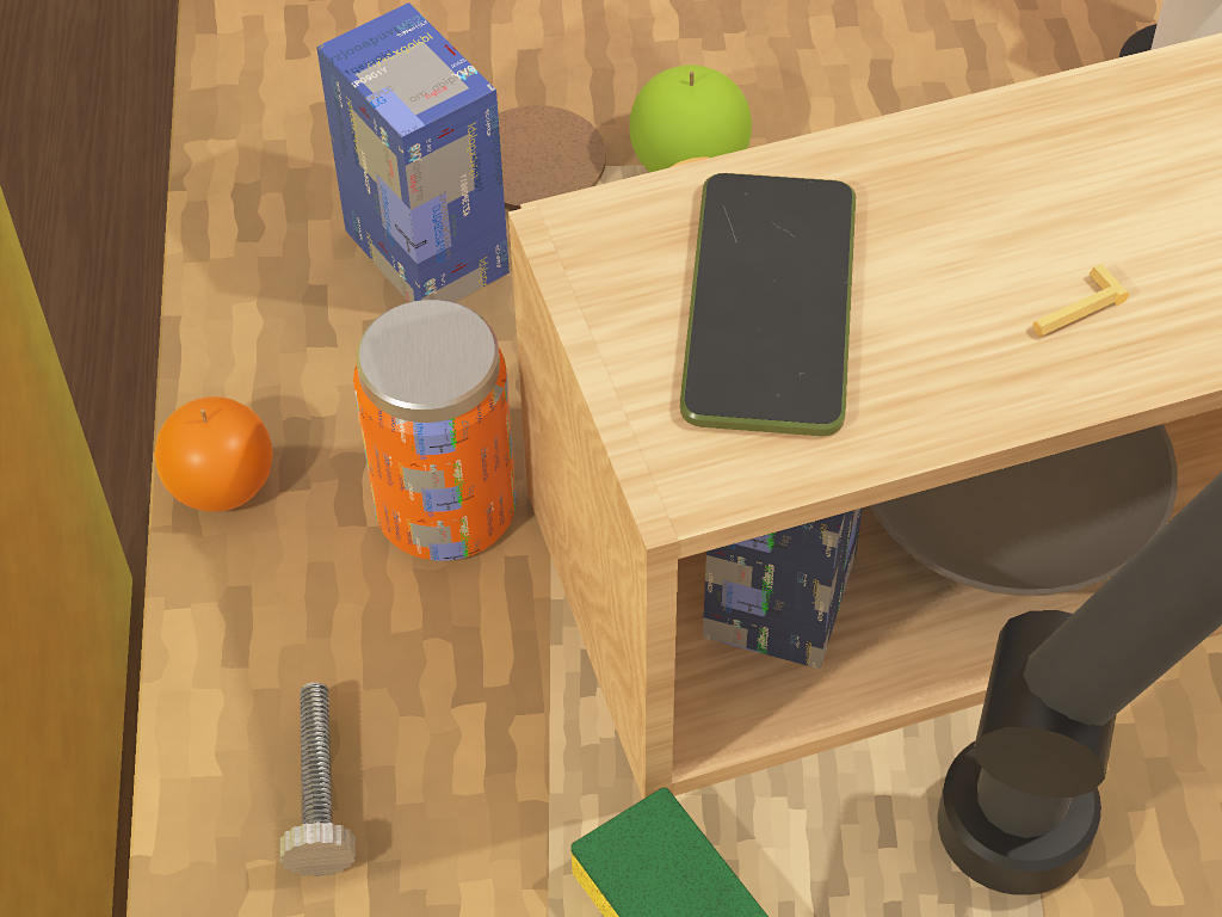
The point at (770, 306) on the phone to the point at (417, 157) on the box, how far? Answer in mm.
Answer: 302
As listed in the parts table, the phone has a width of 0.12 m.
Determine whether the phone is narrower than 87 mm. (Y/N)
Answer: N
